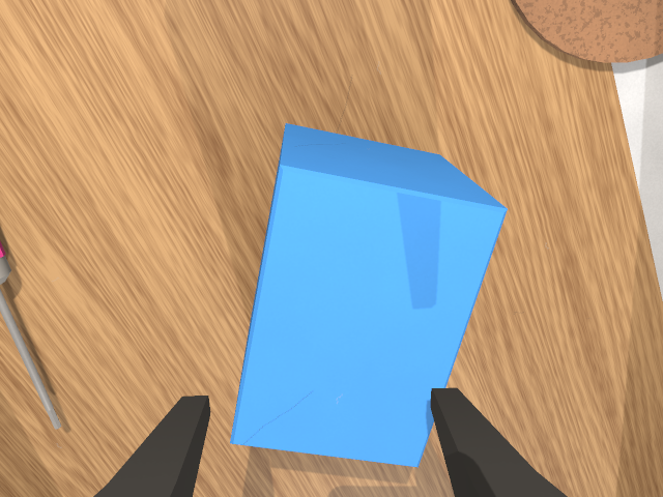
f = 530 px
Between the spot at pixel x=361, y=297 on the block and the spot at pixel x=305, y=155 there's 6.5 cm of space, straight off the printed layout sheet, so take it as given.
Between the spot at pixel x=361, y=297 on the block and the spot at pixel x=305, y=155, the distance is 6.5 cm.
